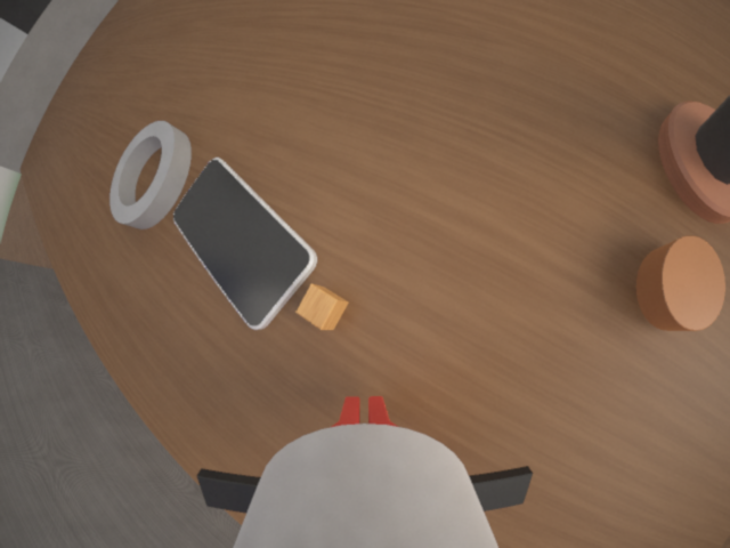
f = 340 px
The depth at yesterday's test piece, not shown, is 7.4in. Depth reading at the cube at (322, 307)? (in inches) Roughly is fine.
roughly 8in
